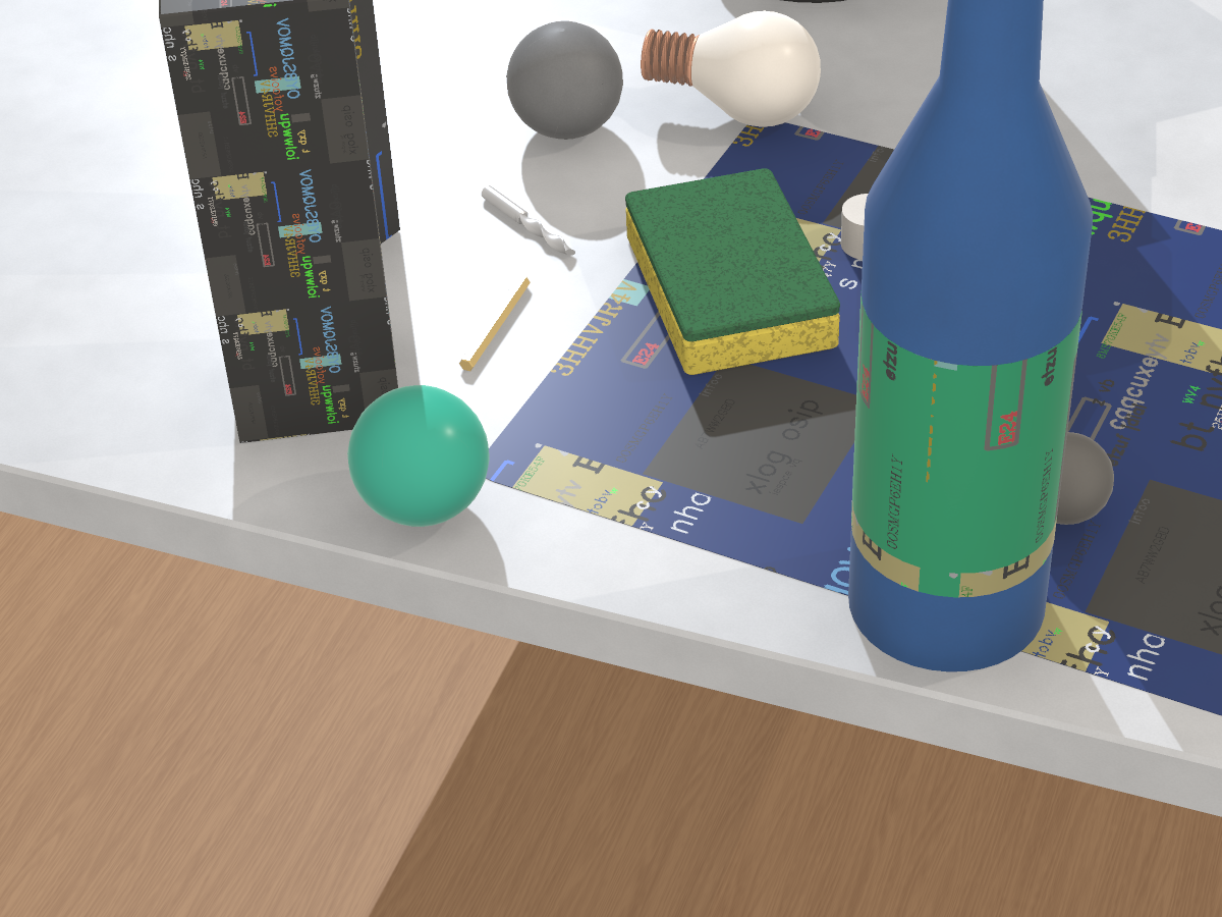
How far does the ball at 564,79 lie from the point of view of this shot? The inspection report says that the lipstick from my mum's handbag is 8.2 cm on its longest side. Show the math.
Actual size ≈ 5.6 cm
Endpoints: (506, 80), (622, 80)
Size in pixels = 622 - 506 = 116 px
Focal length ≈ 2370 px
Distance = focal length × actual size / size in pixels = 2370 × 5.6 / 116 = 114.4 cm
